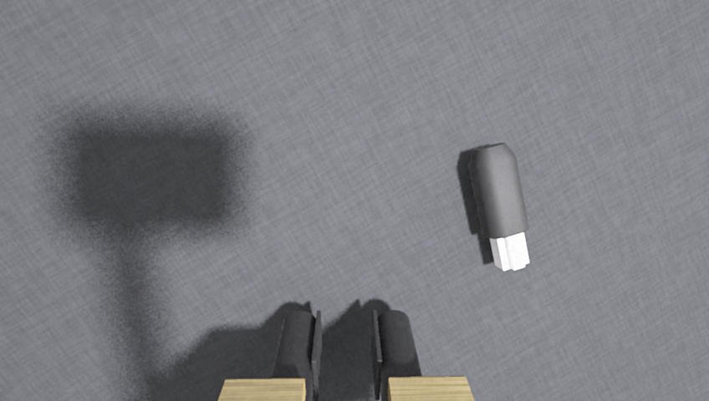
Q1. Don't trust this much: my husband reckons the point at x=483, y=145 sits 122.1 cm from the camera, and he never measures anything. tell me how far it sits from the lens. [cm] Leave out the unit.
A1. 14.2

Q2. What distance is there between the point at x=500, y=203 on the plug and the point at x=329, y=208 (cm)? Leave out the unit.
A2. 6.8

